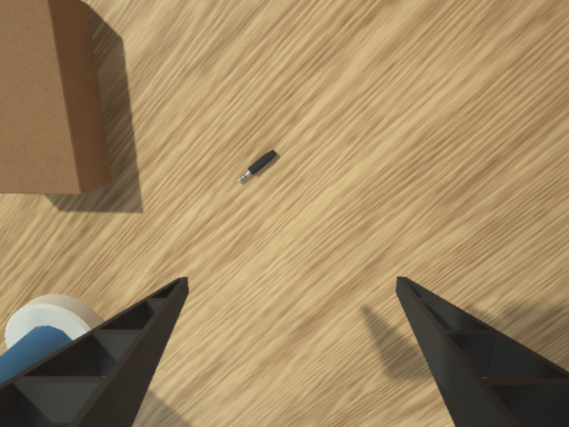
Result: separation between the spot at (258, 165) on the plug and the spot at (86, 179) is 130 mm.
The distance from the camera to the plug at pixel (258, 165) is 286 mm.
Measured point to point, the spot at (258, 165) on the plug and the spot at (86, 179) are 130 mm apart.
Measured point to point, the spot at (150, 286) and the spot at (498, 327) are 325 mm apart.
